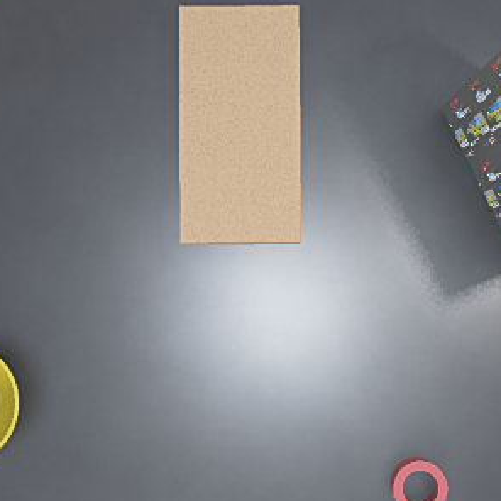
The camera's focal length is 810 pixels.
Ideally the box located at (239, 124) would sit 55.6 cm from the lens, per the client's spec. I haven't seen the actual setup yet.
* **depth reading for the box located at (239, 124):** 71.8 cm
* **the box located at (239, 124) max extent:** 21.2 cm
